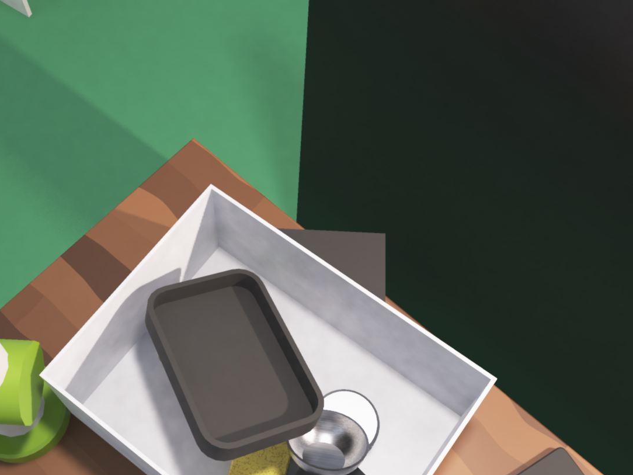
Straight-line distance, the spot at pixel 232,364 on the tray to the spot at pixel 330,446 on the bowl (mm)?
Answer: 147 millimeters
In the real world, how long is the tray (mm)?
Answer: 221 millimeters
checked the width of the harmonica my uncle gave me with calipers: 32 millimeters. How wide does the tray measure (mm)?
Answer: 152 millimeters
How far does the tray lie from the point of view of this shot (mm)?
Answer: 998 millimeters
